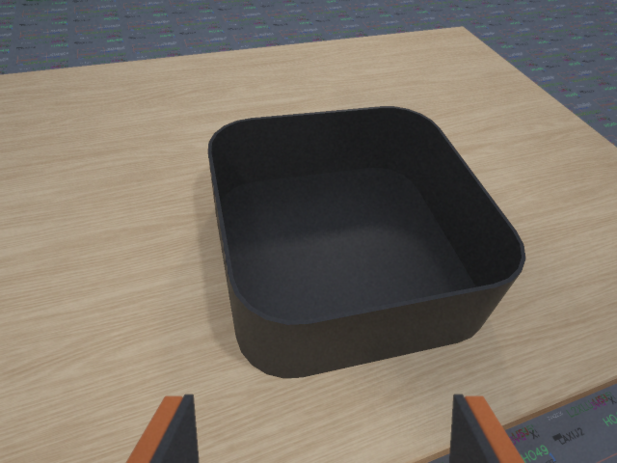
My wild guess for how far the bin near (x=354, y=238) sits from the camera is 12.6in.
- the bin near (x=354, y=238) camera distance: 17in
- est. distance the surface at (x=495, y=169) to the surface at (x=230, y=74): 14.9in
